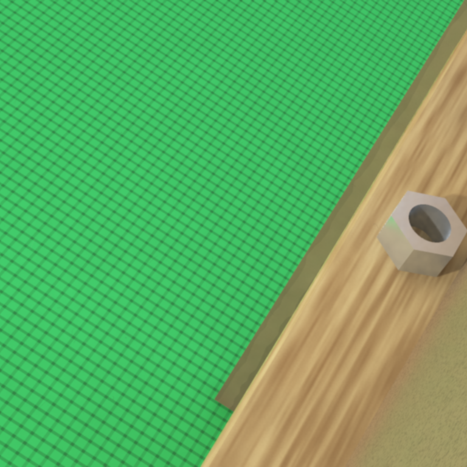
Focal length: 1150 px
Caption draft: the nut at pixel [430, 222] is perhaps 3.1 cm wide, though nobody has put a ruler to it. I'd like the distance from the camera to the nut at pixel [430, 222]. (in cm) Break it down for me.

Real span ≈ 3.2 cm
Edge pixels: (392, 214), (453, 255)
Apparent span = √((453 − 392)² + (255 − 214)²) = 73 px
Depth = focal length × real span ÷ apparent span = 1150 × 3.2 ÷ 73 = 50.4 cm
